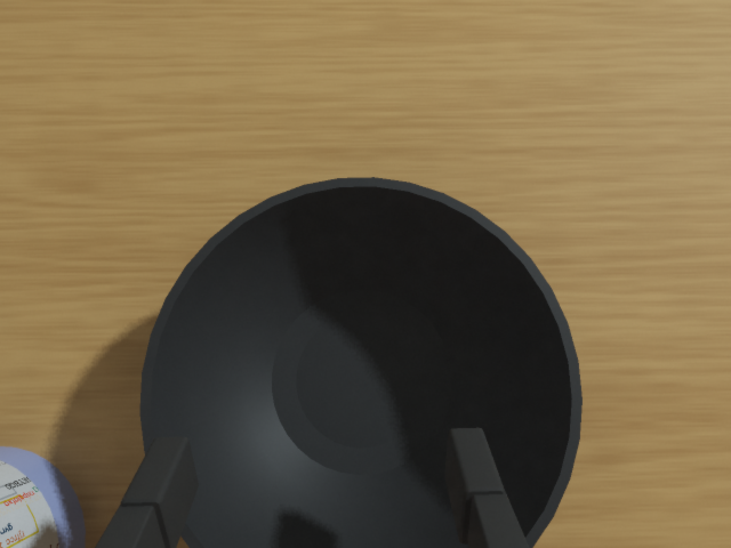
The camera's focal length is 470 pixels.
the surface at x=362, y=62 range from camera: 202 mm
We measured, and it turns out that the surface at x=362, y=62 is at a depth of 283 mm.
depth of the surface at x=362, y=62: 283 mm
